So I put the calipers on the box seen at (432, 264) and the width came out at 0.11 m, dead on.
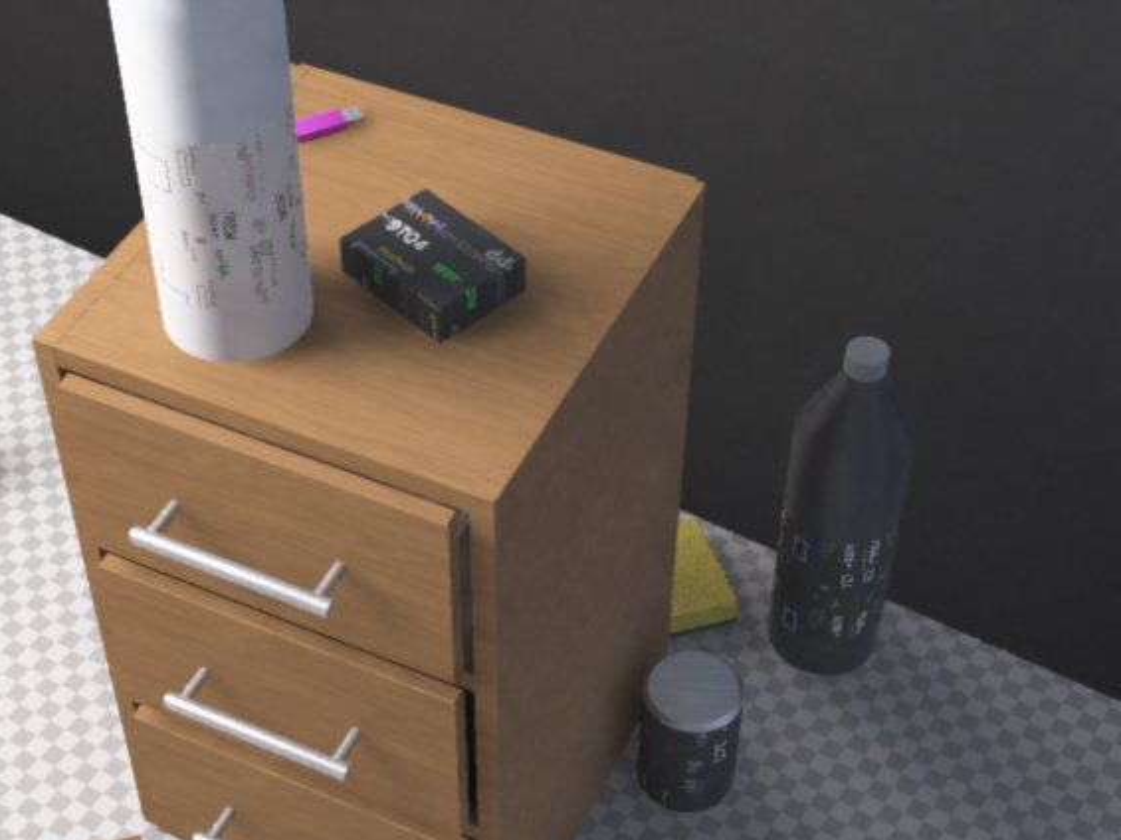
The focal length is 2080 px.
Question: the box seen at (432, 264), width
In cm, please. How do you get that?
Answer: True size ≈ 11.0 cm (as stated)
So the width is 11.0 cm.
